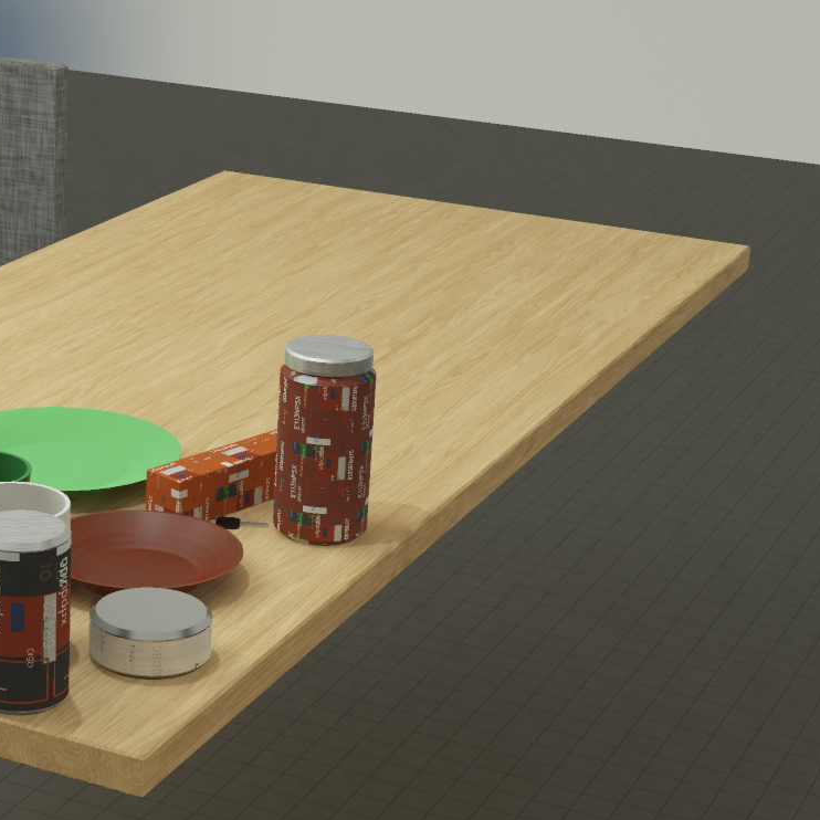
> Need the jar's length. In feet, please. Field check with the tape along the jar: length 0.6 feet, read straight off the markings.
The stated value is 0.6 feet.
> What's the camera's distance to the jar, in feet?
The camera is 6.6 feet from the jar.
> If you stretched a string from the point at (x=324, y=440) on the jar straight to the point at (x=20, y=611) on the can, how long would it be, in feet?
1.4 feet
